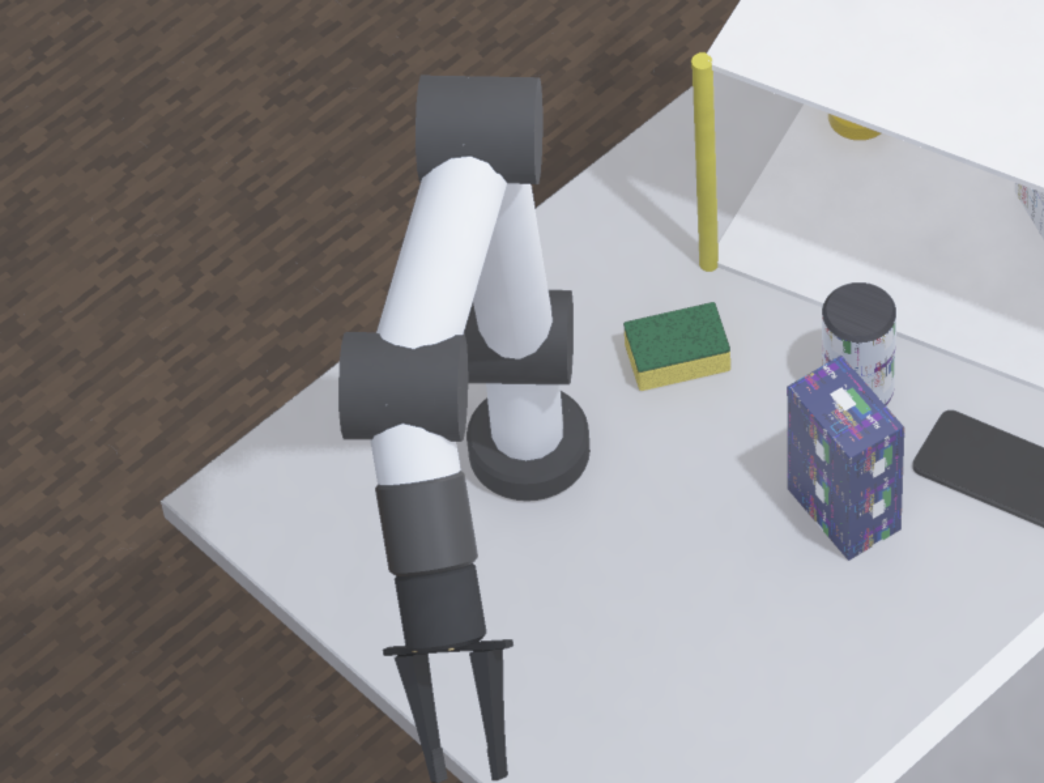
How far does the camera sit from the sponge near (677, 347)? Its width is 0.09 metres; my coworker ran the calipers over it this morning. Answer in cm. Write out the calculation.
Physical span = 9.0 cm (your figure)
Edges: (629, 357), (726, 335)
Apparent span = √((726 − 629)² + (357 − 335)²) = 99 px
Focal length ≈ 4110 px
Depth = focal length × physical span / apparent span = 4110 × 9.0 / 99 = 373.6 cm
